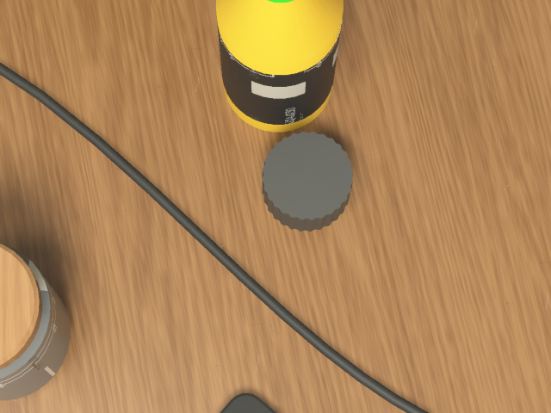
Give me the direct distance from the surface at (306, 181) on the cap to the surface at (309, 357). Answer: 9.7 centimetres
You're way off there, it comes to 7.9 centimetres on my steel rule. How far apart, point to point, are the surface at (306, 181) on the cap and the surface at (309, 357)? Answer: 7.9 centimetres
